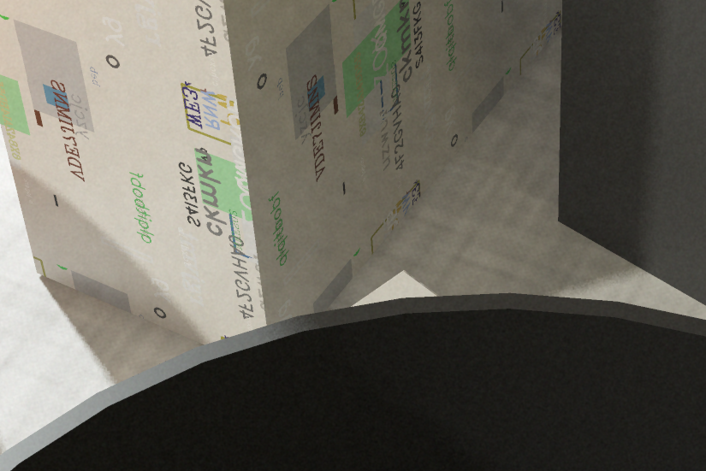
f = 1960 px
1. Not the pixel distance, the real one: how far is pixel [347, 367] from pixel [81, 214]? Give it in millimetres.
About 129 mm
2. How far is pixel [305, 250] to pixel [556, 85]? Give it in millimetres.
About 93 mm
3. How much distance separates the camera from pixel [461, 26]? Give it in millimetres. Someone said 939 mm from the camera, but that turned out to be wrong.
About 411 mm
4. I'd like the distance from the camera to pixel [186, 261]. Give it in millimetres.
About 379 mm
